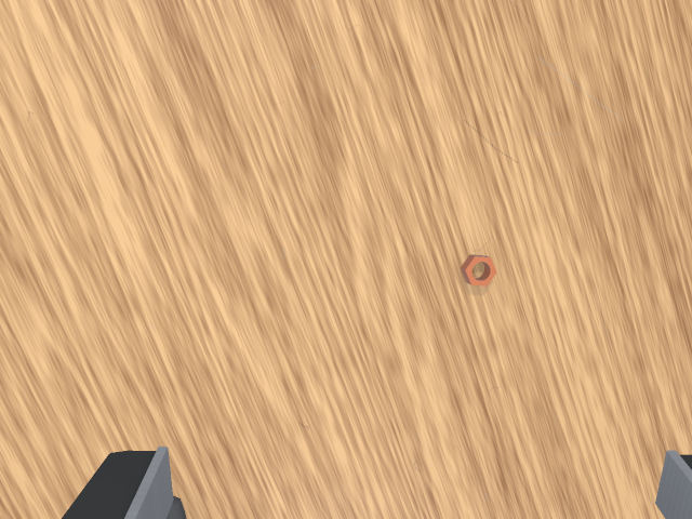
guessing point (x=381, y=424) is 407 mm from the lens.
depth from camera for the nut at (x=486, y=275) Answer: Approx. 203 mm
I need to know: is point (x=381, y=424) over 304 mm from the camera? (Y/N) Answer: N
